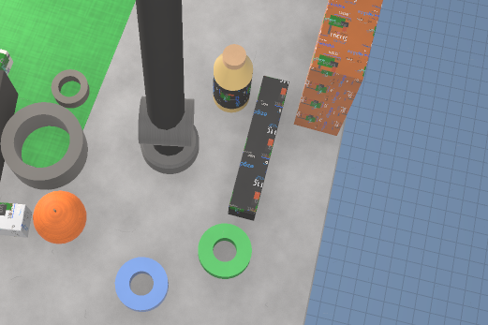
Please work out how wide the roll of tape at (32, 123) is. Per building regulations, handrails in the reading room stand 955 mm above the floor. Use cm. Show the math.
Distance from the camera ~ 110.3 cm
Opposite edges: (8, 164), (81, 128)
Span in the image = sqrt((81 - 8)**2 + (164 - 128)**2) = 81 px
Focal length ~ 820 px
Actual span = distance from the camera * span in the image / focal length = 110.3 * 81 / 820 = 10.9 cm
